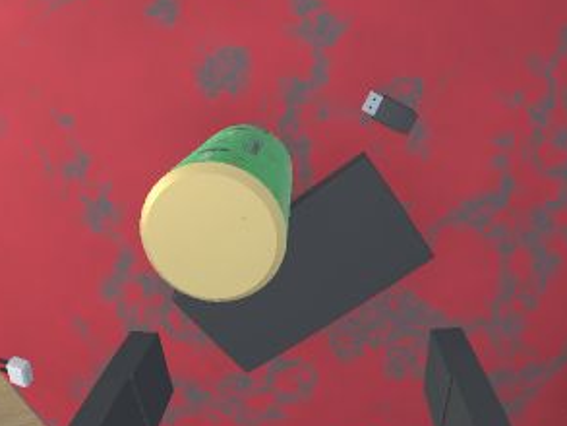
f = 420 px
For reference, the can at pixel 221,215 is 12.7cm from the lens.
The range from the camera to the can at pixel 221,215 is 12.7cm.
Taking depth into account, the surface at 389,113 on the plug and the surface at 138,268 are 16.3cm apart.
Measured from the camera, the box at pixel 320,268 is 21.3cm away.
